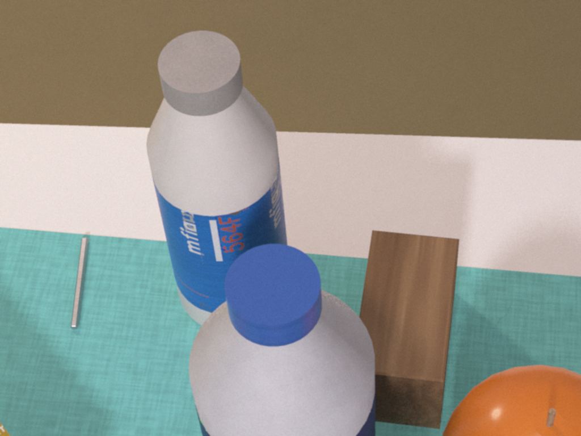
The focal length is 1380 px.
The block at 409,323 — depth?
55.7 cm
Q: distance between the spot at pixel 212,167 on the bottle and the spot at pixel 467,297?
15.5 cm
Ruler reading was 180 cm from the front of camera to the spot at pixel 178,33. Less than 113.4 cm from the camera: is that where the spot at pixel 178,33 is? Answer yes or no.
no
